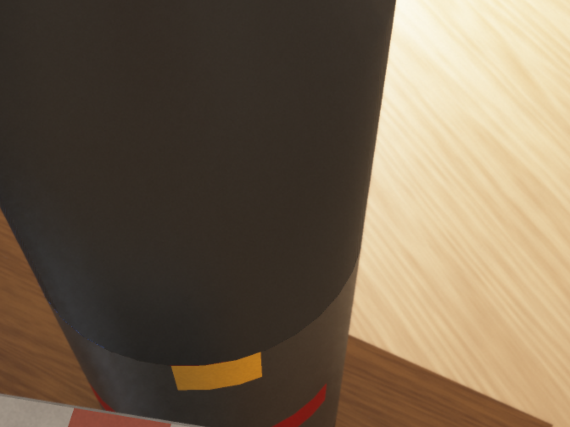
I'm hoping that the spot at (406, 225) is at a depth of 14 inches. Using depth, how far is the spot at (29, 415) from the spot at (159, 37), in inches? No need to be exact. 3 inches
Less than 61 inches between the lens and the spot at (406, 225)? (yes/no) yes
